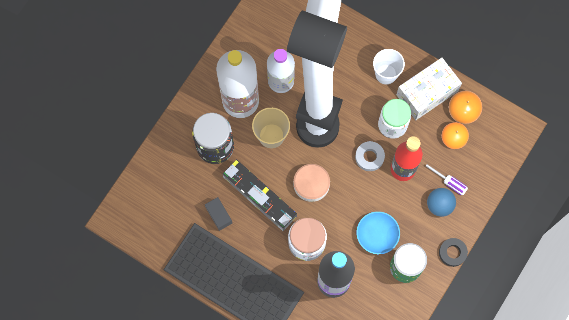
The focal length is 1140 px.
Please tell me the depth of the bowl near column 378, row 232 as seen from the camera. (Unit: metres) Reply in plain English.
The range from the camera to the bowl near column 378, row 232 is 2.66 meters.
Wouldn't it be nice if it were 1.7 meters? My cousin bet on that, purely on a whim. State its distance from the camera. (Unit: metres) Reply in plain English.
The depth of the bowl near column 378, row 232 is 2.66 meters.
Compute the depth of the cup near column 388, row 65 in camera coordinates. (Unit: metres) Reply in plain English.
The camera sees the cup near column 388, row 65 at a depth of 2.76 meters.
